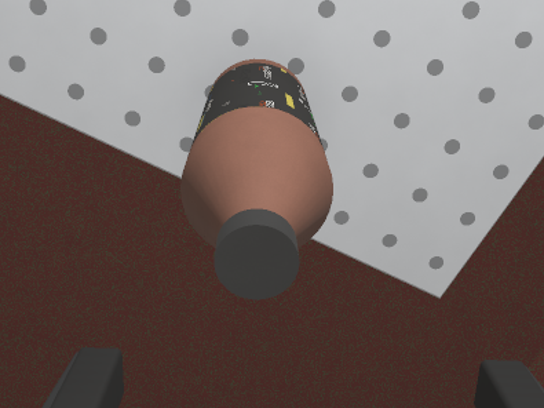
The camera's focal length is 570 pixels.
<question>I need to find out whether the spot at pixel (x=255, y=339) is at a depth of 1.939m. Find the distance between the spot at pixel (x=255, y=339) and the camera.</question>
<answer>1.41m</answer>
